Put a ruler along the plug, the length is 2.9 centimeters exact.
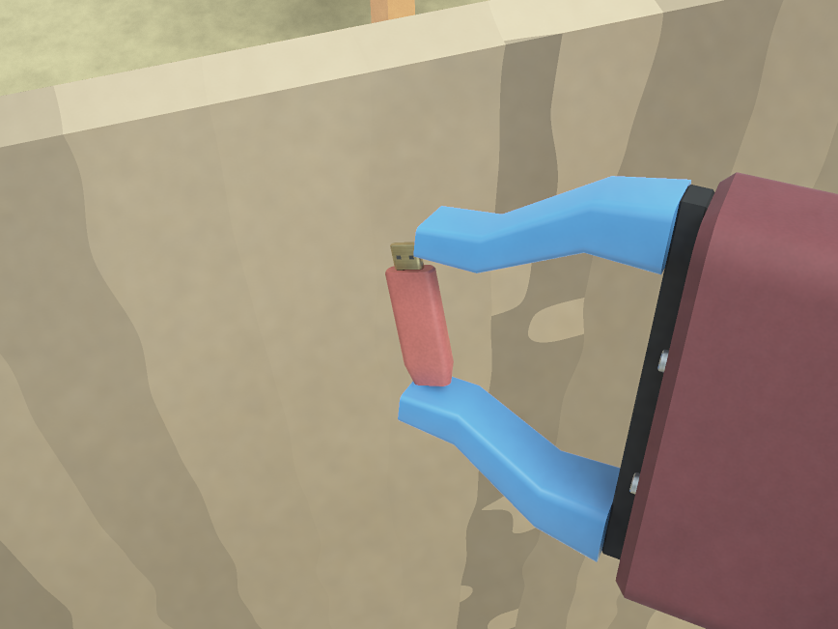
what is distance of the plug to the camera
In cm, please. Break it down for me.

True size ≈ 2.9 cm (as stated)
Opposite edges: (404, 242), (433, 384)
Apparent size = √((433 - 404)² + (384 - 242)²) = 145 px
Focal length ≈ 990 px
Depth = focal length × true size / apparent size = 990 × 2.9 / 145 = 19.8 cm
